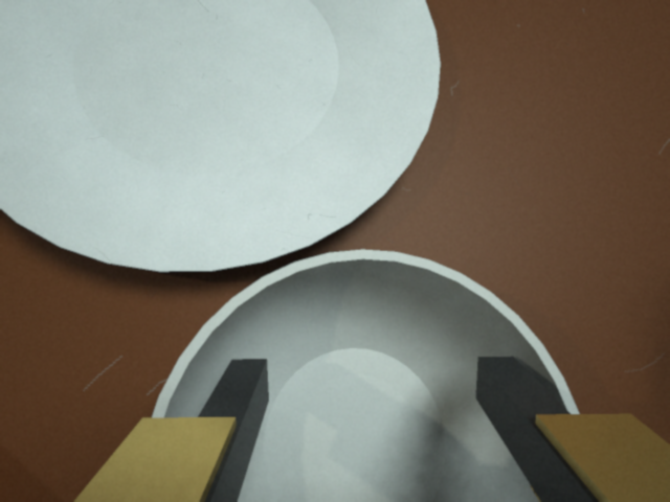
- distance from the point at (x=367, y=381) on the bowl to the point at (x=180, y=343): 7.2 cm
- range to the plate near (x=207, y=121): 17 cm
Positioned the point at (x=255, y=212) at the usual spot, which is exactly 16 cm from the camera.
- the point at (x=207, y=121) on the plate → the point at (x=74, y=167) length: 5.8 cm
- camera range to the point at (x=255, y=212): 16 cm
